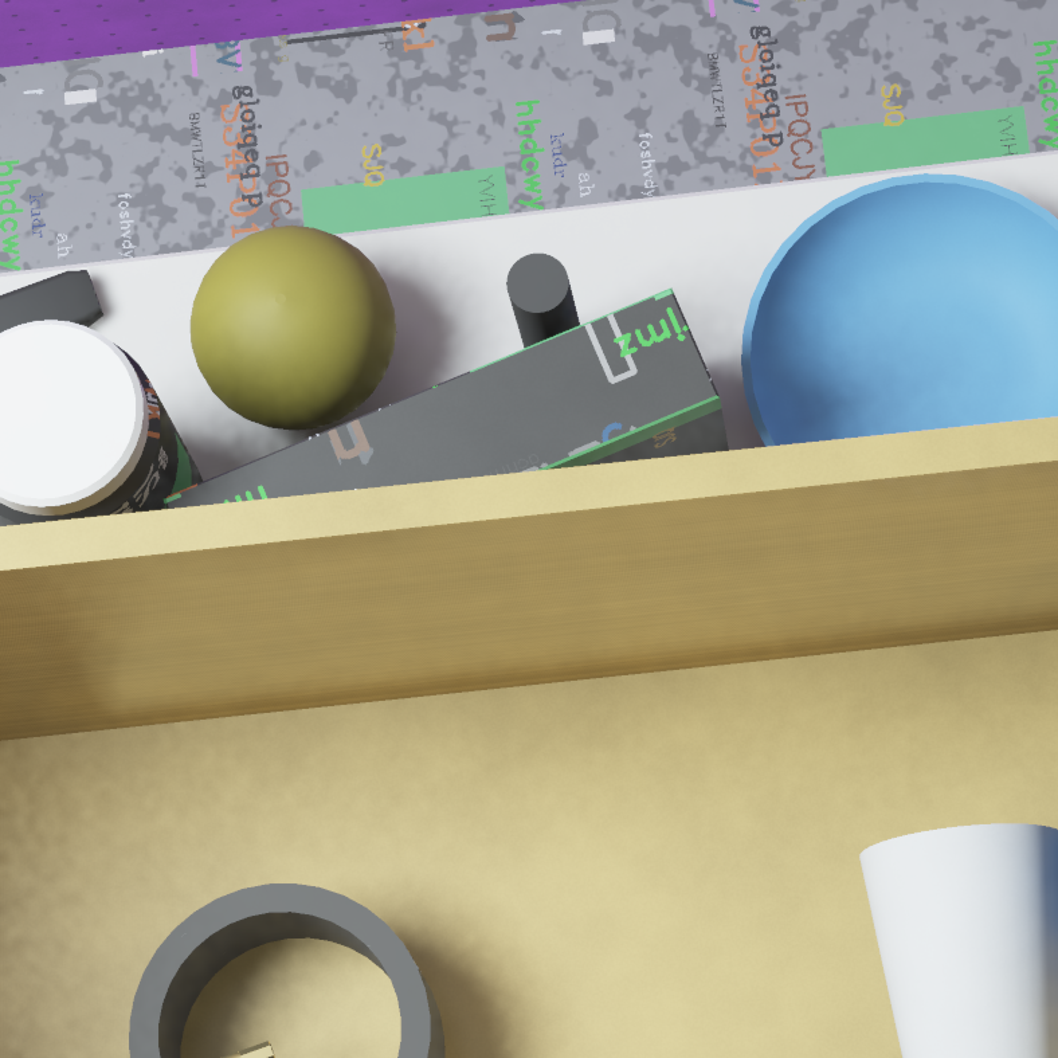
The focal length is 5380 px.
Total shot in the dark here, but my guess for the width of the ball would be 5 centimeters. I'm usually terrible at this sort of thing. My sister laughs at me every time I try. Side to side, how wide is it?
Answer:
7 centimeters.
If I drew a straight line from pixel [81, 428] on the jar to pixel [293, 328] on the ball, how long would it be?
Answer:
10 centimeters.
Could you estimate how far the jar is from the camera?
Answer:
164 centimeters.
